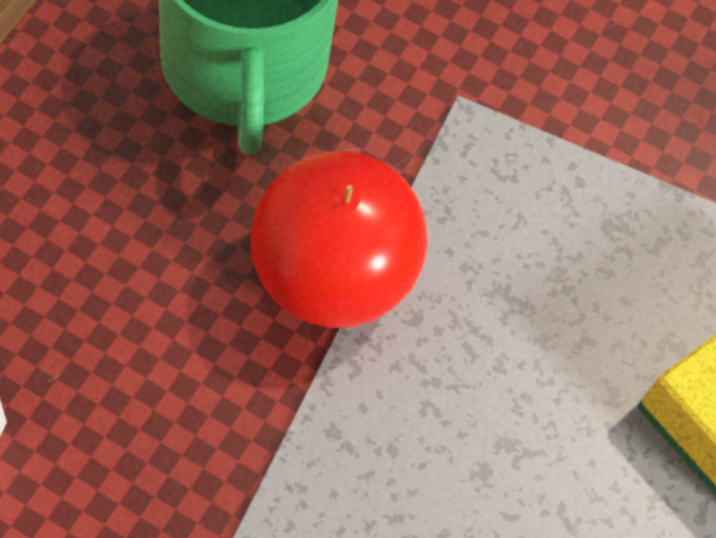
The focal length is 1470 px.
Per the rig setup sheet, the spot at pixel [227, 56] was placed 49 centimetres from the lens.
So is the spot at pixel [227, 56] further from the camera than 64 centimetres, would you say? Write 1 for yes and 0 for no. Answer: 0
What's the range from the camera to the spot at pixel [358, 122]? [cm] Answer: 53 centimetres
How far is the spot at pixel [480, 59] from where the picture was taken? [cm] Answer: 55 centimetres
